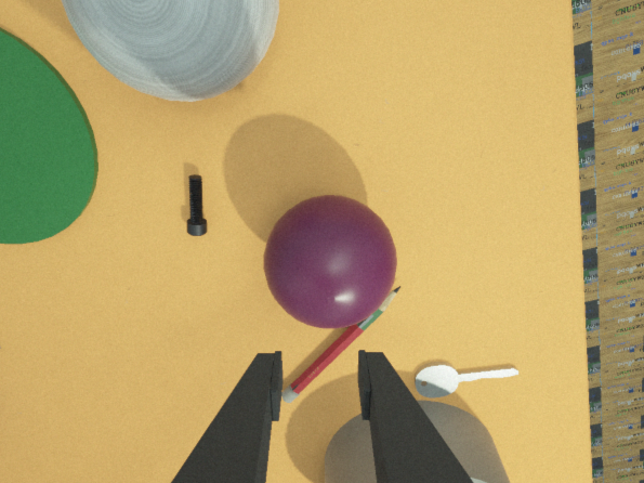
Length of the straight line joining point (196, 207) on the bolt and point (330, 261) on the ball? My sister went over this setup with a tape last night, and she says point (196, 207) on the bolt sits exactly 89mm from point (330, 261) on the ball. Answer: 89mm
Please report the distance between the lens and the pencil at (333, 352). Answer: Around 279mm
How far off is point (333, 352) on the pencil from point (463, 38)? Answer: Around 190mm
